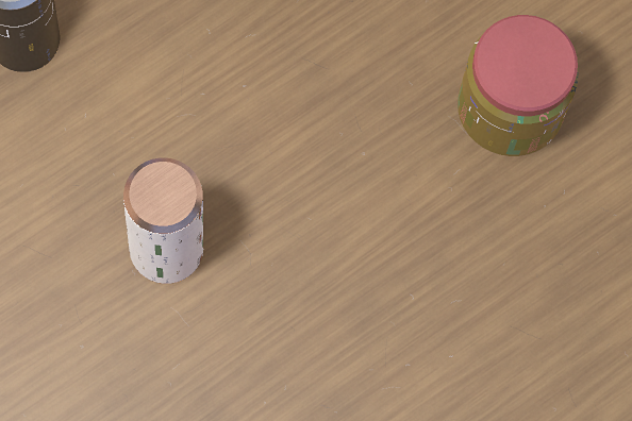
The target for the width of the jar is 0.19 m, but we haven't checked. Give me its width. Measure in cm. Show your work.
Distance from the camera: about 169.4 cm
Endpoints: (466, 68), (570, 102)
Apparent size = sqrt((570 - 466)^2 + (102 - 68)^2) = 109 px
Focal length: about 2440 px
Actual size = distance from the camera * apparent size / focal length = 169.4 * 109 / 2440 = 7.6 cm
